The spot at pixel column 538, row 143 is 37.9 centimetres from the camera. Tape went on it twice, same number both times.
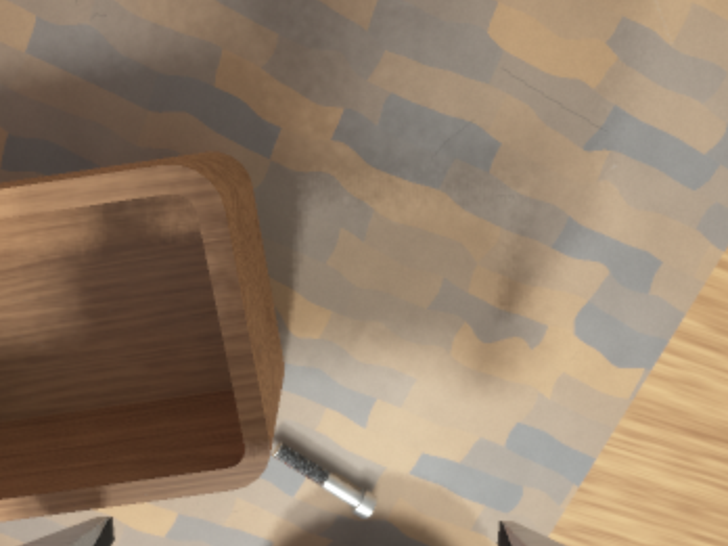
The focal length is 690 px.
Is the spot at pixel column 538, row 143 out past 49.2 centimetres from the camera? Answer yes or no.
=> No
